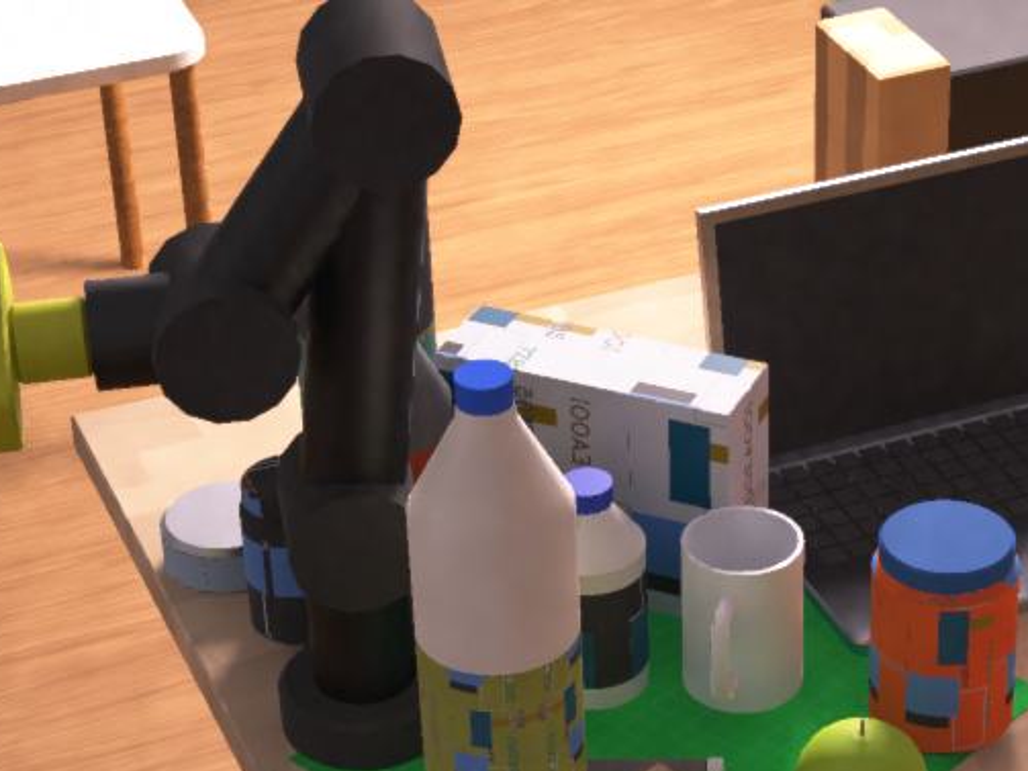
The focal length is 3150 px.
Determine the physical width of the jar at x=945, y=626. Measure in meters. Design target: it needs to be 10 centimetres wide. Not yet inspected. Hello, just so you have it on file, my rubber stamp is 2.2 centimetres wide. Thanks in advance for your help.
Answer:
0.08
